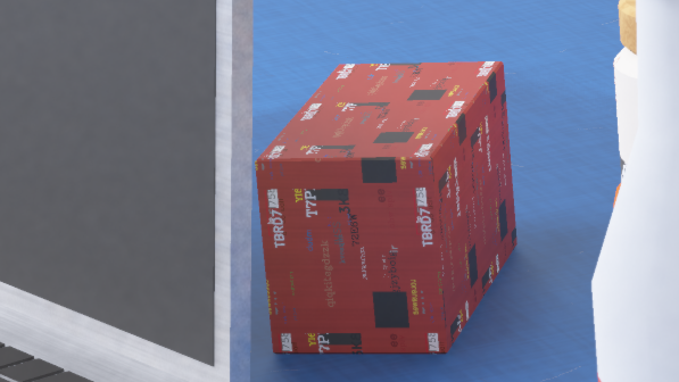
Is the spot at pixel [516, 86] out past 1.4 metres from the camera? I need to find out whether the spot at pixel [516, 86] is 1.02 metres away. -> Yes.
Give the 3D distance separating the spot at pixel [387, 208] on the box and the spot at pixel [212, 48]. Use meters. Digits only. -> 0.1
